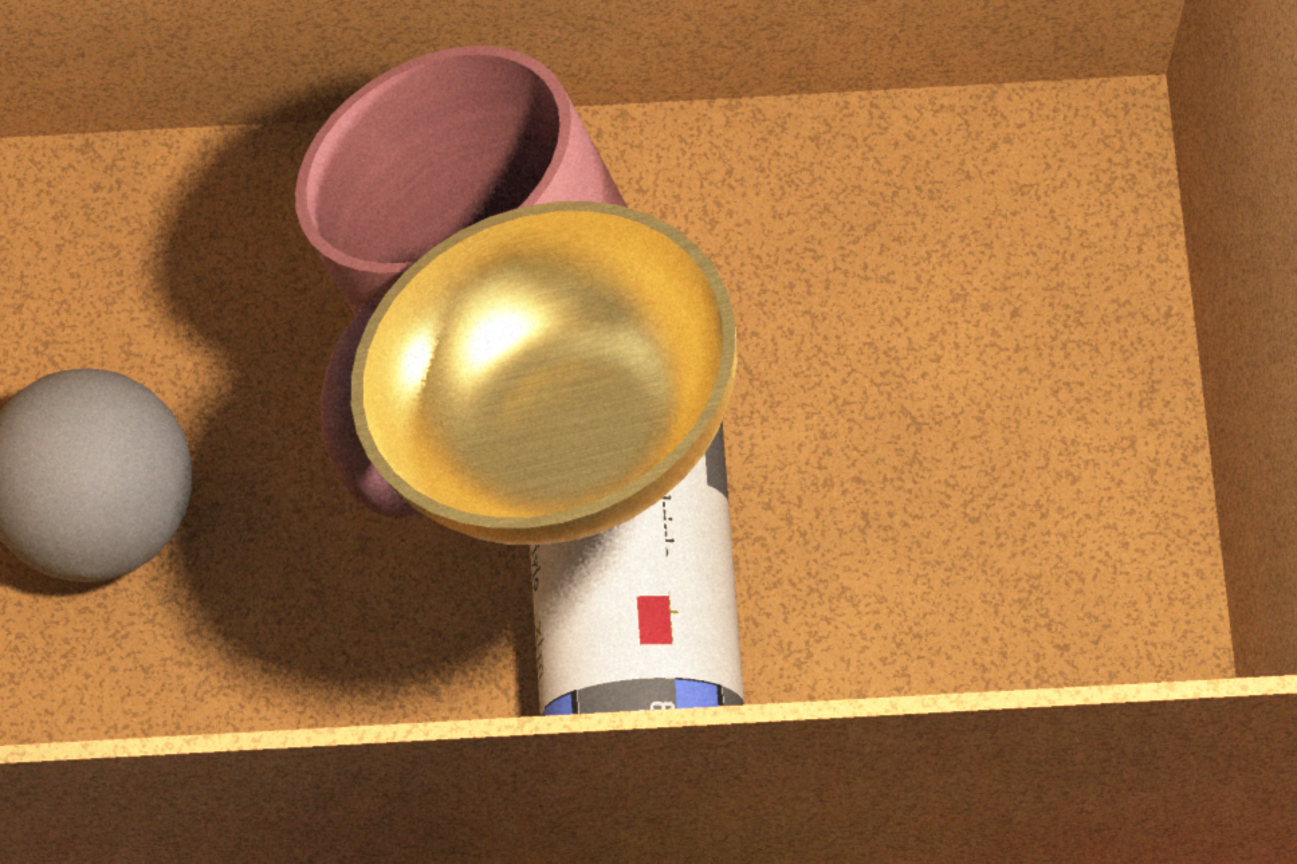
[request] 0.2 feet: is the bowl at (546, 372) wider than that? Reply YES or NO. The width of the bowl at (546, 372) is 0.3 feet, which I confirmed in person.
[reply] YES
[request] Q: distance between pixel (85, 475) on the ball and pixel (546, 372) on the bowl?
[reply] about 0.5 feet
